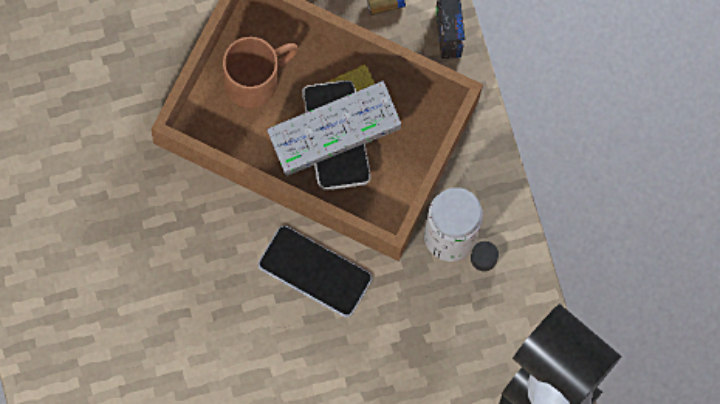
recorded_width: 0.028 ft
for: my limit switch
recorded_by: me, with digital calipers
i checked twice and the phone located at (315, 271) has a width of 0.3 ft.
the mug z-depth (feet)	17.3
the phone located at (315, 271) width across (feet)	0.3
